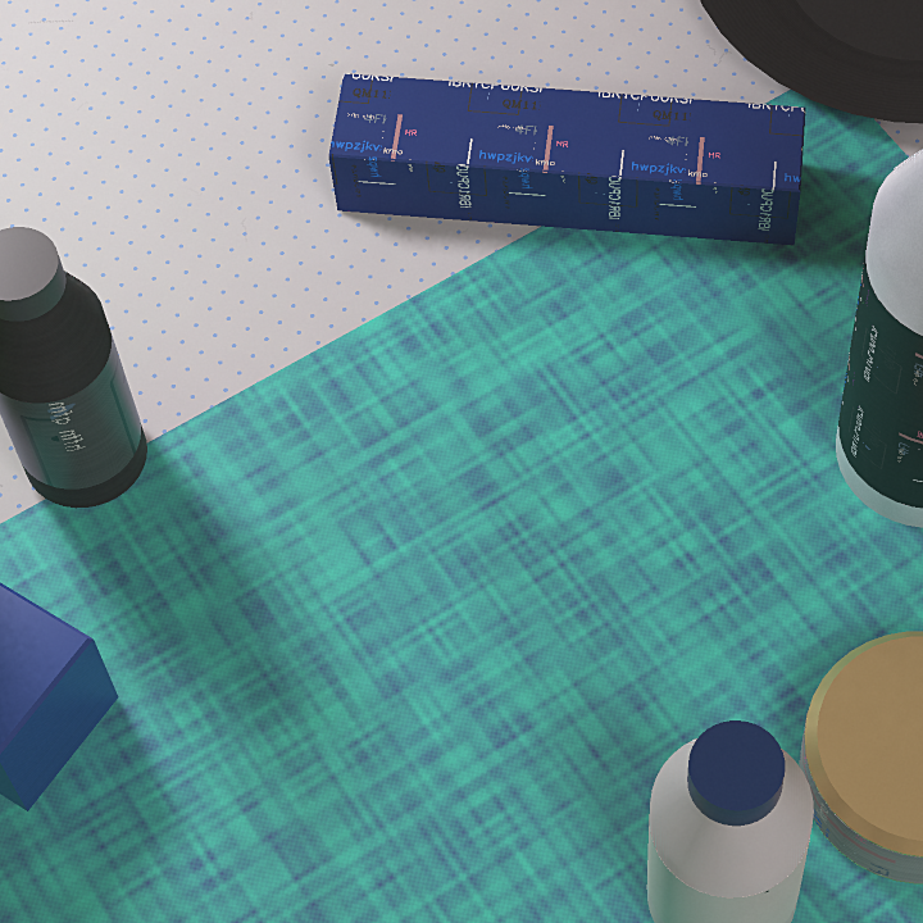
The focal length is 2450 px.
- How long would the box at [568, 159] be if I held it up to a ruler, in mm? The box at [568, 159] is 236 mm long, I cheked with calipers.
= 236
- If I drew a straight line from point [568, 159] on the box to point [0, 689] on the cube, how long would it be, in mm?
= 385
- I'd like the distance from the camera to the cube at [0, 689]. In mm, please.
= 1064
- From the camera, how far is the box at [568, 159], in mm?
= 1228
